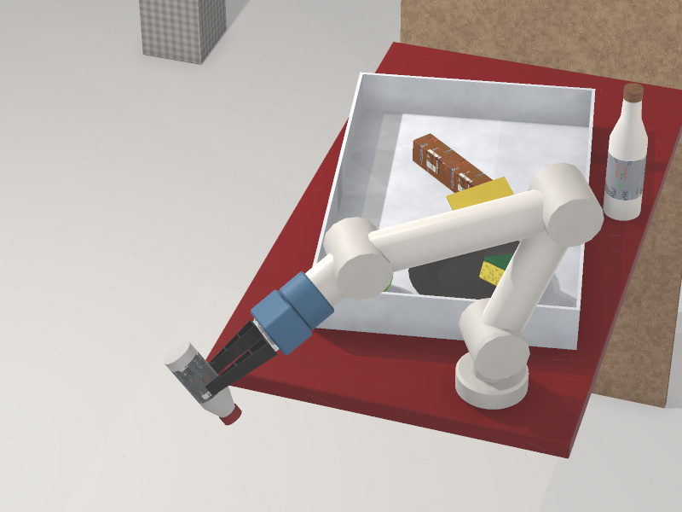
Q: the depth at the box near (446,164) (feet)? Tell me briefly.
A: Its depth is about 10.7 ft.
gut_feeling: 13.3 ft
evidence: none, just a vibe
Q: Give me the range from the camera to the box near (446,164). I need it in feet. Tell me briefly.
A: 10.7 ft or so.
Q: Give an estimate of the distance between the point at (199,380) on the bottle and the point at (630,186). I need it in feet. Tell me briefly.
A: ~2.7 ft
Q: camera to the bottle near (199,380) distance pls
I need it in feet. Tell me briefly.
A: Roughly 9 ft.
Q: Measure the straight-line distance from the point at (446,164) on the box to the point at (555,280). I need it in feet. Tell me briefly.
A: roughly 1 ft
